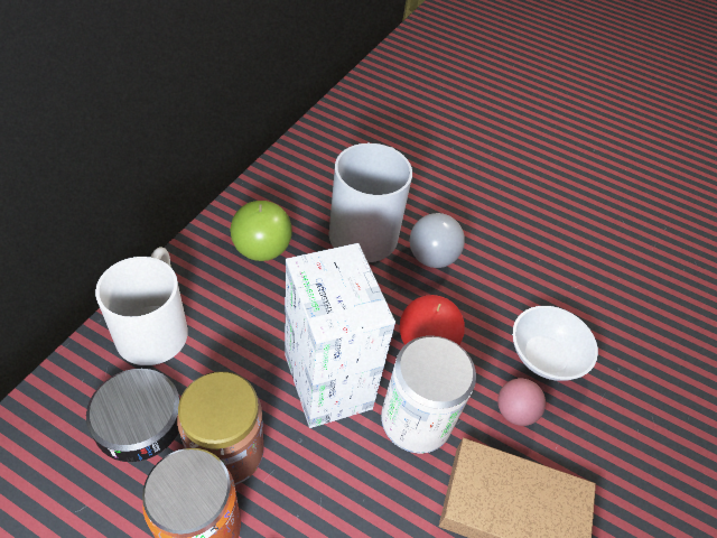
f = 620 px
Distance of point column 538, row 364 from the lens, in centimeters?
Around 69.6 cm
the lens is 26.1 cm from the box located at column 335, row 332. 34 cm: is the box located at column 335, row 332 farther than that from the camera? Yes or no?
No
